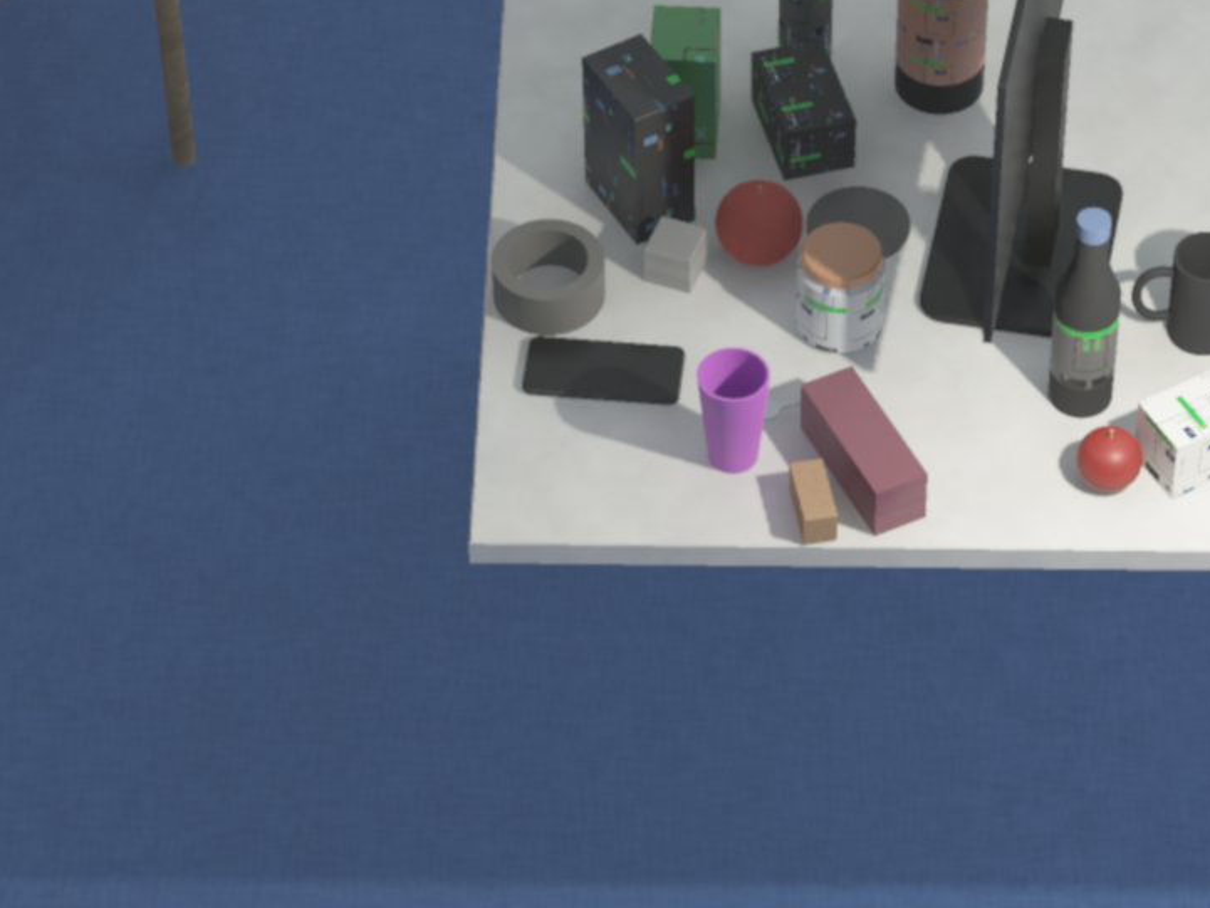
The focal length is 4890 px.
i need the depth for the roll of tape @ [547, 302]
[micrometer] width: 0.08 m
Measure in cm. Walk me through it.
True span = 8.0 cm (as stated)
Endpoints: (492, 276), (605, 276)
Span in the image = 605 - 492 = 113 px
Depth = focal length · true span / span in the image = 4890 · 8.0 / 113 = 346.2 cm
